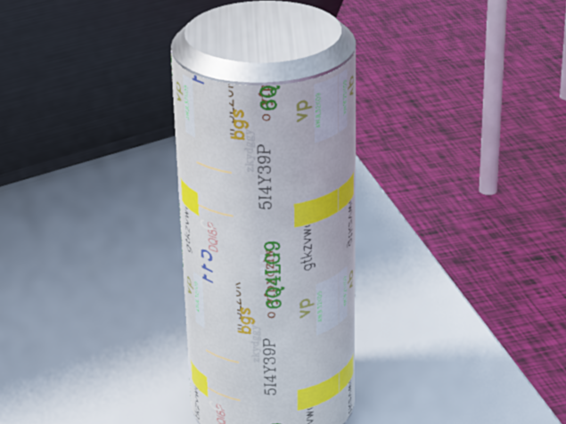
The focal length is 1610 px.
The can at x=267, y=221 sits 0.459 metres from the camera.
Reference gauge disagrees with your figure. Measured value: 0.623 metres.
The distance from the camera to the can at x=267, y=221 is 0.623 metres.
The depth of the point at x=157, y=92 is 0.899 metres.
